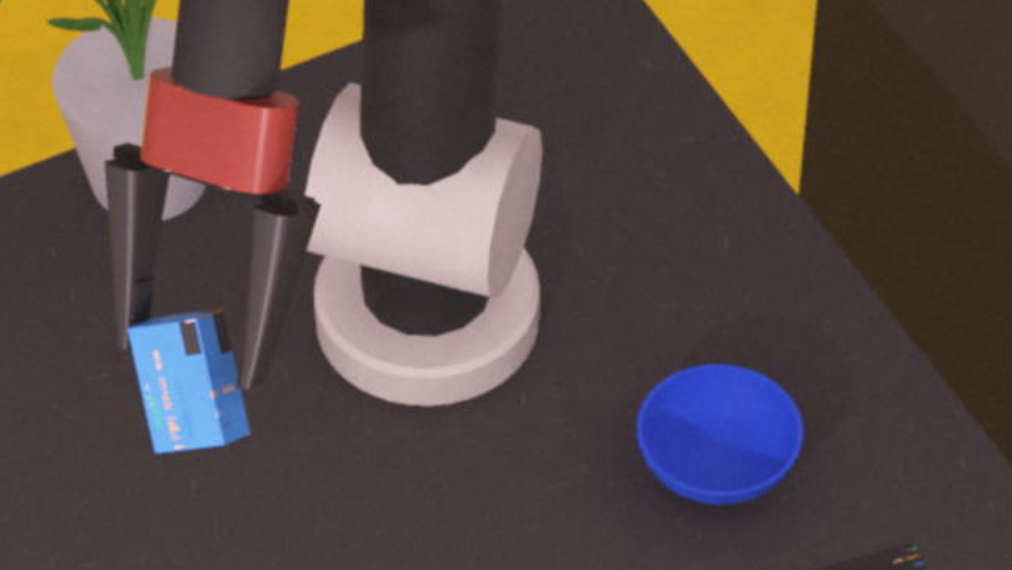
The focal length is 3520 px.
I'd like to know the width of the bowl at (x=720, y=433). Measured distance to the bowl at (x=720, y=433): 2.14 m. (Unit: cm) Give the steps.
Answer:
Distance ≈ 214.0 cm (given)
Endpoints: (638, 433), (801, 433)
Size in the image = 801 − 638 = 163 px
Physical size = distance × size in the image / focal length = 214.0 × 163 / 3520 = 9.9 cm
